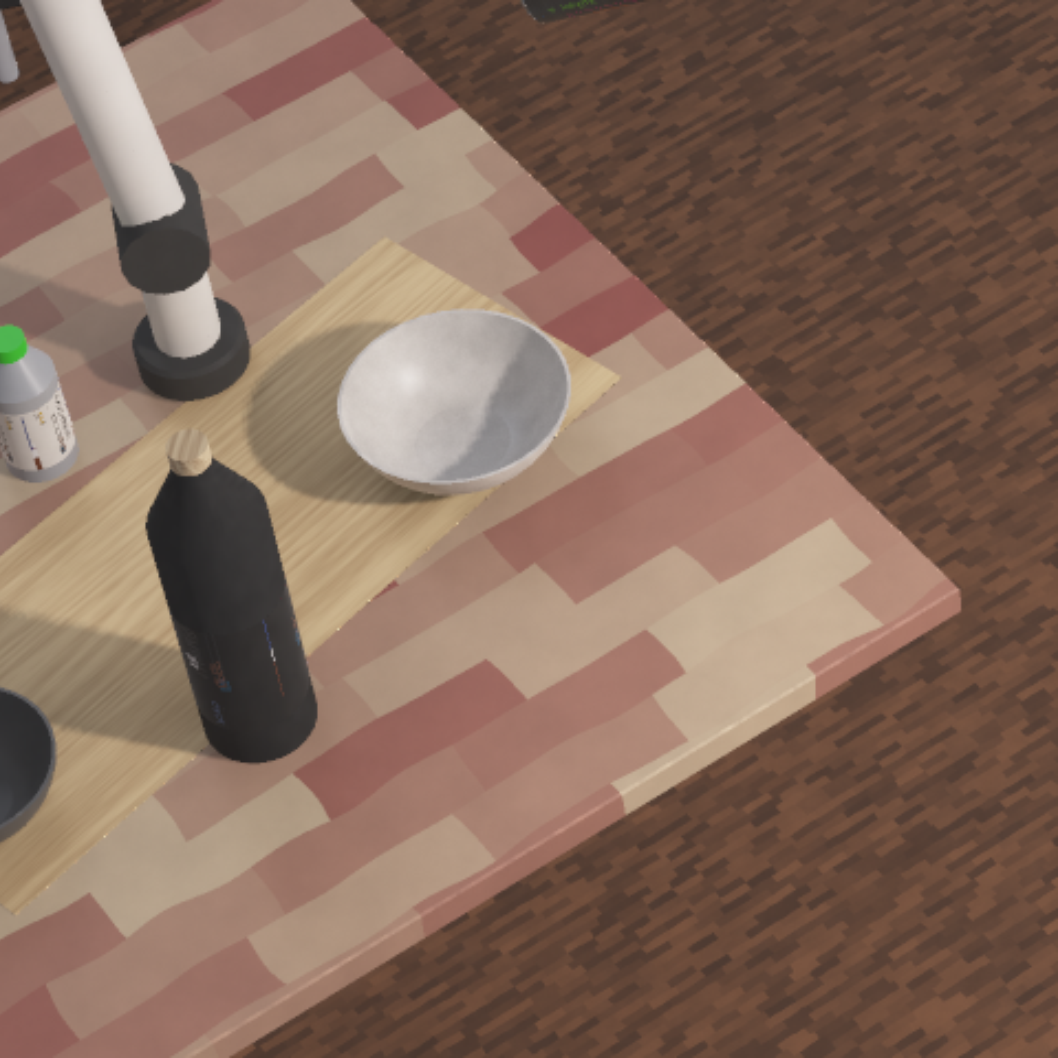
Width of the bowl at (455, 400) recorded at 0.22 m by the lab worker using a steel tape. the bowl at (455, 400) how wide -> 0.22 m
